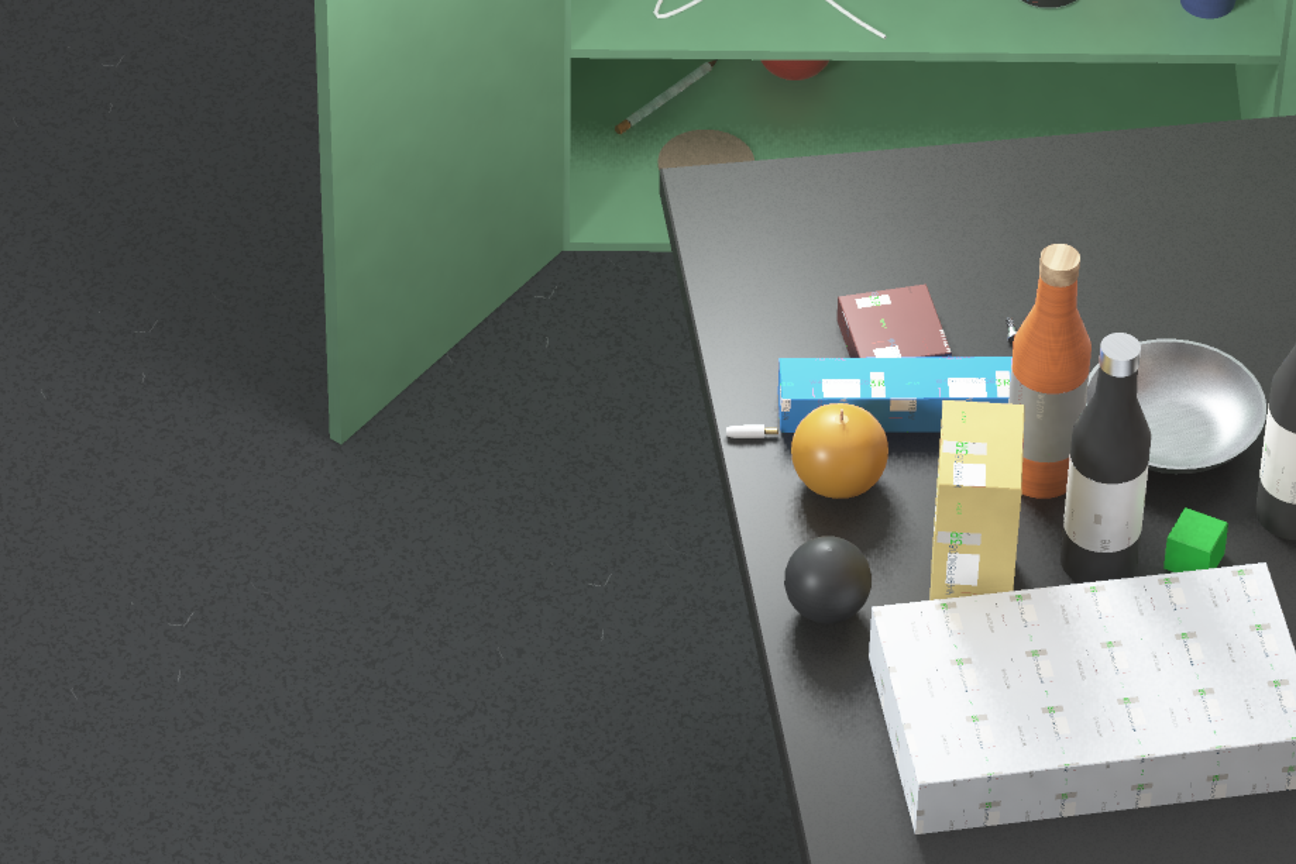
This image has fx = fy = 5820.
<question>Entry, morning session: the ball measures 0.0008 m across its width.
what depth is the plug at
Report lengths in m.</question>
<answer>4.57 m</answer>
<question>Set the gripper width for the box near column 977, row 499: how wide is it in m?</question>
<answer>0.06 m</answer>
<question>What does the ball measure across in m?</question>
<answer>0.0008 m can't be right. It looks like about 0.07 m.</answer>
